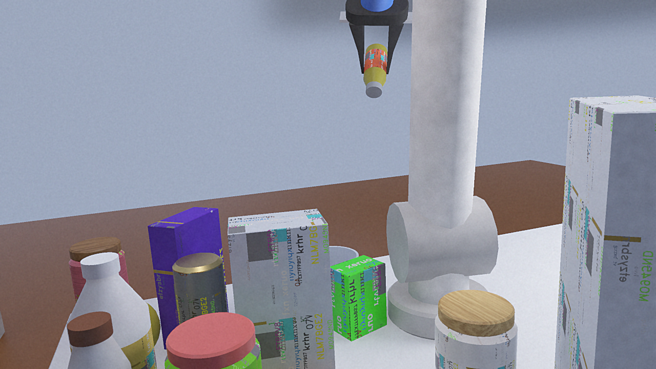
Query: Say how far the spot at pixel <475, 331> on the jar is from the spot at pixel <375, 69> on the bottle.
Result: Approx. 0.558m
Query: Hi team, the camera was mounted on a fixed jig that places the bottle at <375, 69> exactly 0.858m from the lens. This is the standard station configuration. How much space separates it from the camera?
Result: 0.858m
